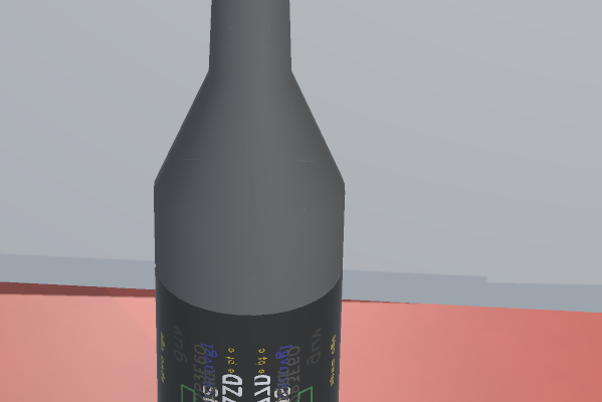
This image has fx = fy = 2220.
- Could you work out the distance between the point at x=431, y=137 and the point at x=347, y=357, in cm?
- 28.8 cm
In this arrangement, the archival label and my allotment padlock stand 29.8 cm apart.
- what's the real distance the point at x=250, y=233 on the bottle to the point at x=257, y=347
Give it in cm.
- 5.2 cm
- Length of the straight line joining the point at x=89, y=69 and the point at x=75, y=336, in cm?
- 26.9 cm
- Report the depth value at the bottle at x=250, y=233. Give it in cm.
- 85 cm
